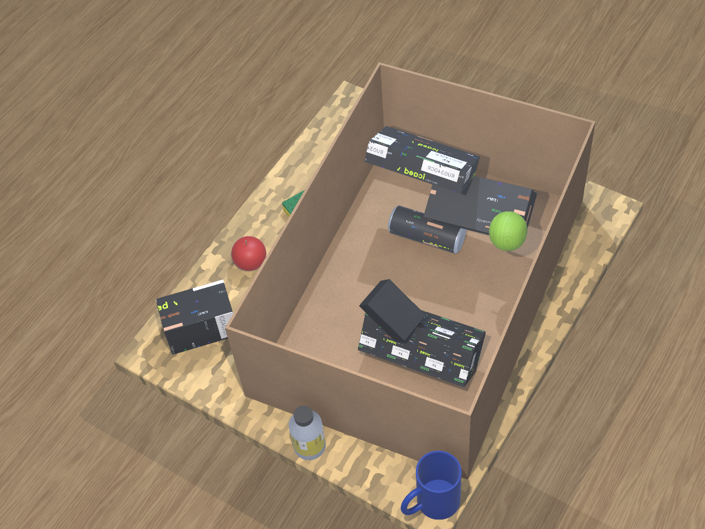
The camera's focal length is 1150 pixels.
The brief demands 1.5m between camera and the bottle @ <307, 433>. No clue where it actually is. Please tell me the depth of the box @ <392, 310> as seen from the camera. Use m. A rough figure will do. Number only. 1.9
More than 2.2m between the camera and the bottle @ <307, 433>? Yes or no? no
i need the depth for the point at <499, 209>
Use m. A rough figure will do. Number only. 2
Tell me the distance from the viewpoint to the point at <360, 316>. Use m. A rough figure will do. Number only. 2
